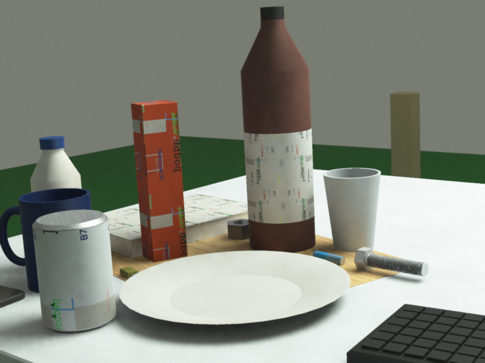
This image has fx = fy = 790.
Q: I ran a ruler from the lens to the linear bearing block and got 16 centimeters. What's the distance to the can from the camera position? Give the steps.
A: True size ≈ 7.2 cm
Edges: (37, 275), (111, 267)
Size in the image = √((111 − 37)² + (275 − 267)²) = 74 px
Distance from the camera = focal length × true size / size in the image = 790 × 7.2 / 74 = 76.9 cm
